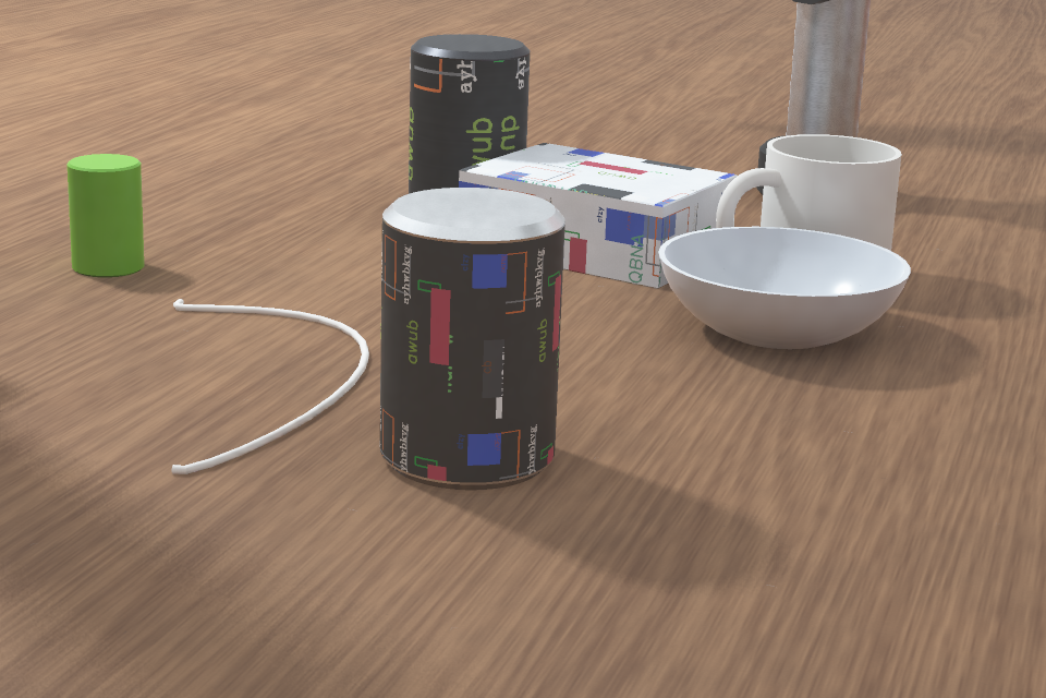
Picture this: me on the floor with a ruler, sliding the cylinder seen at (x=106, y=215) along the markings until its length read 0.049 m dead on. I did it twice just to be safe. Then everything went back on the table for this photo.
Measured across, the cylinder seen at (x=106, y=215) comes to 0.028 m.
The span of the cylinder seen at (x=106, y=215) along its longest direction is 0.049 m.
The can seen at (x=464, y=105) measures 0.052 m across.
